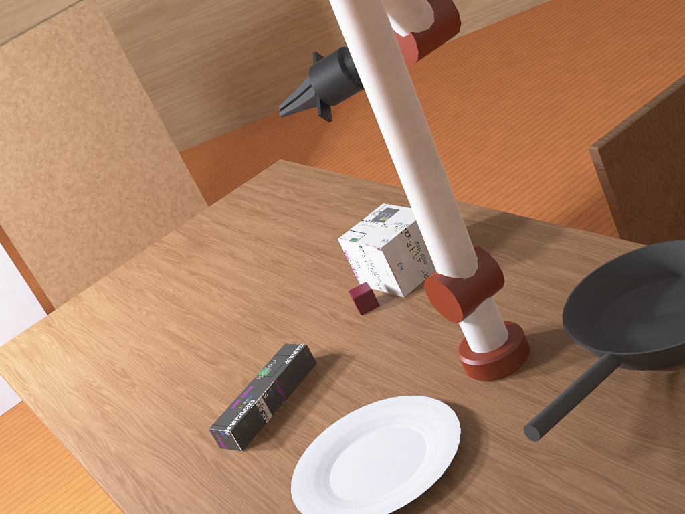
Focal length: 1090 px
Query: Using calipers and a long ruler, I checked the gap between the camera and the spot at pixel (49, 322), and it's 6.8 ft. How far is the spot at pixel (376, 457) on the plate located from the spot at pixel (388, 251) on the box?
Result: ~1.2 ft
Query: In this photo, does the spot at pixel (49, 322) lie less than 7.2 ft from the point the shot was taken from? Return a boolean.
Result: true
